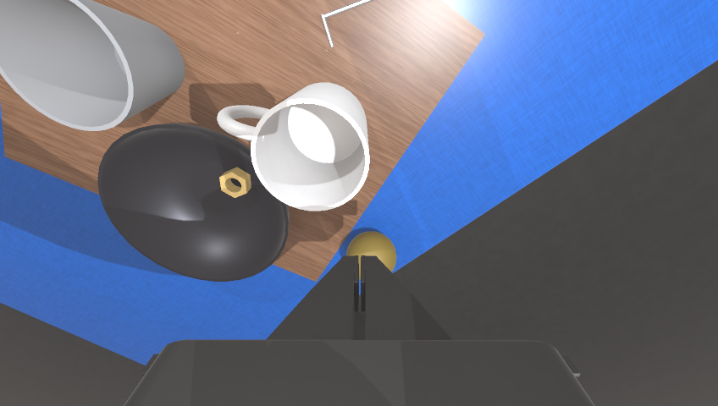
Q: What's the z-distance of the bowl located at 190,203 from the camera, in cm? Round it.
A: 30cm
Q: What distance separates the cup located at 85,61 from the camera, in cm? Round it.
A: 21cm
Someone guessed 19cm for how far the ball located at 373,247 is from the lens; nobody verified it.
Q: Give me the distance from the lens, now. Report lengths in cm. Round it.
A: 28cm
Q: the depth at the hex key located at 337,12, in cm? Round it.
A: 21cm
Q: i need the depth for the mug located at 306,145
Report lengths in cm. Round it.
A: 27cm
